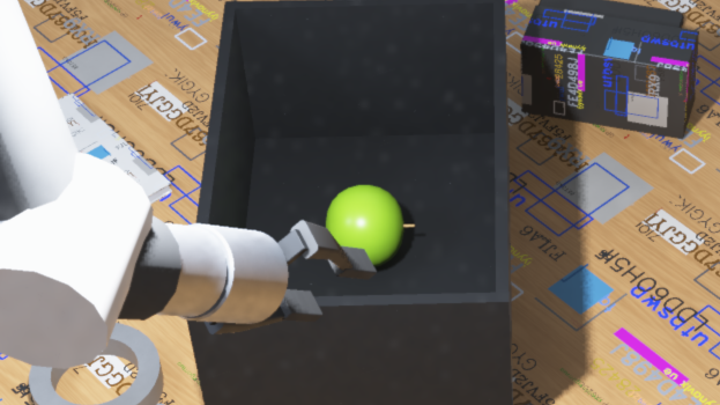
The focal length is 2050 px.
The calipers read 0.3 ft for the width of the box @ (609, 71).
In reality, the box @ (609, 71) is 0.3 ft wide.
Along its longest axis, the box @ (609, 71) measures 0.5 ft.
